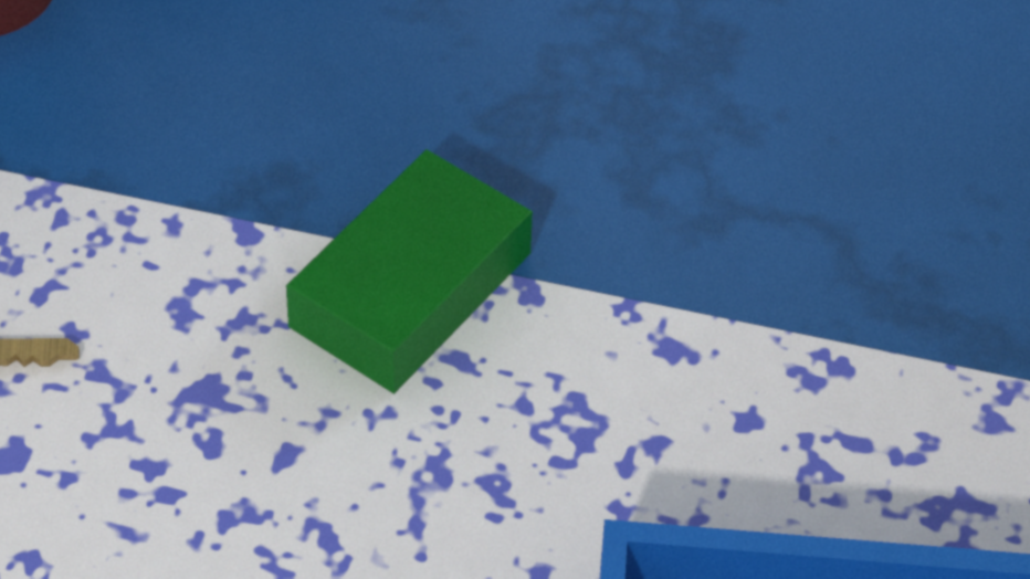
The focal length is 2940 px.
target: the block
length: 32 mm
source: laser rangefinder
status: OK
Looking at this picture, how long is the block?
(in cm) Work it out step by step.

Real span: about 3.2 cm (from the question)
There's nothing to calculate: the length is 3.2 cm.
